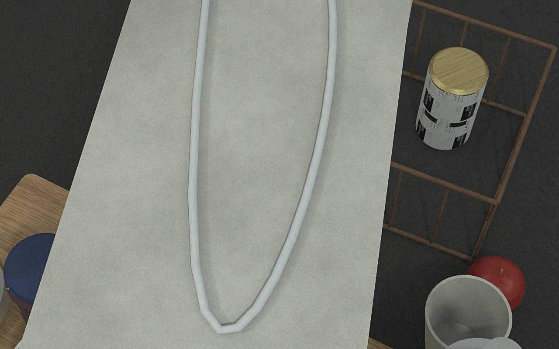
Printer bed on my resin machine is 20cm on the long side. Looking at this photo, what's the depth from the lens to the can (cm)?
About 103.5cm

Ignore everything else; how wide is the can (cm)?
About 6.4cm

